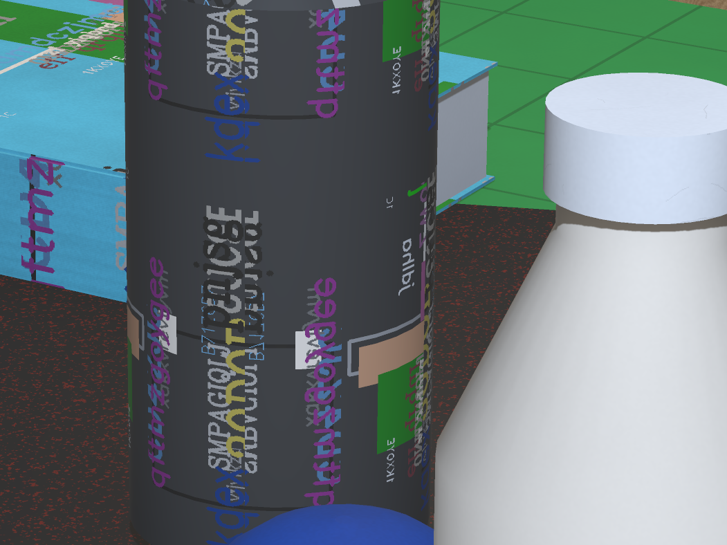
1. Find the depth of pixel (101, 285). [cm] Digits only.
96
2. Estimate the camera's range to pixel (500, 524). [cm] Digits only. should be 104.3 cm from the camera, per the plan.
53.5
